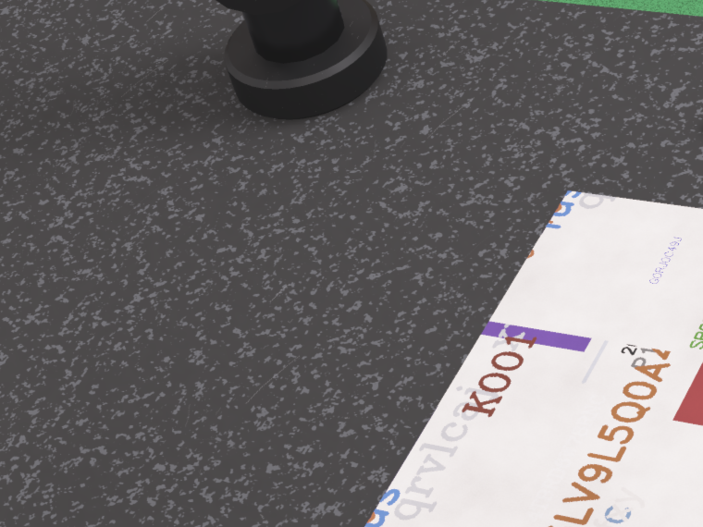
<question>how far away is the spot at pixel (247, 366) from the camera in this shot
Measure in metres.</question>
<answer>1.53 m</answer>
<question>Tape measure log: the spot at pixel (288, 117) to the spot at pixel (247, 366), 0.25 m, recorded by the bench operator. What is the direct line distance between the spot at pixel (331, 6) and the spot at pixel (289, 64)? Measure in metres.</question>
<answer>0.05 m</answer>
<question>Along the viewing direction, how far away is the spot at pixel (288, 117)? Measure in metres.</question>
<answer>1.75 m</answer>
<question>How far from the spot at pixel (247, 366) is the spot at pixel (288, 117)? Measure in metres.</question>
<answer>0.25 m</answer>
